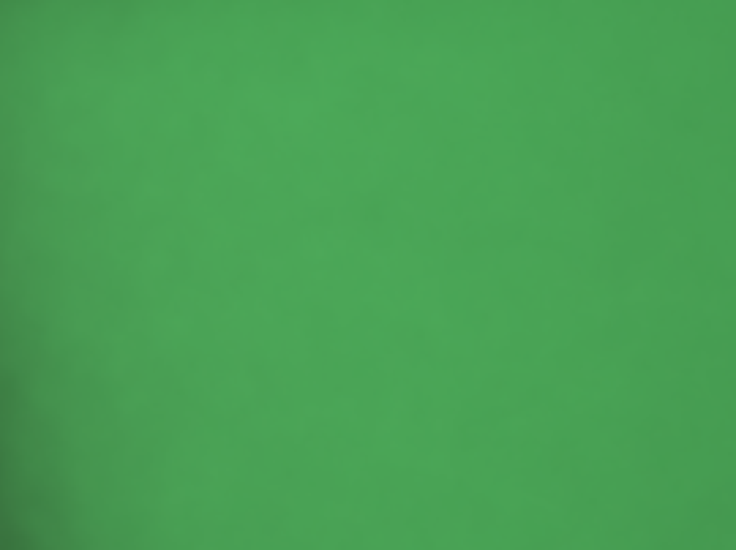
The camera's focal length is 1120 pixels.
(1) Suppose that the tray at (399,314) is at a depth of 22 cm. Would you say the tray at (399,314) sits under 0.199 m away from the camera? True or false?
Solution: false
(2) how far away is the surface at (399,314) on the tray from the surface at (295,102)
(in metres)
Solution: 0.045
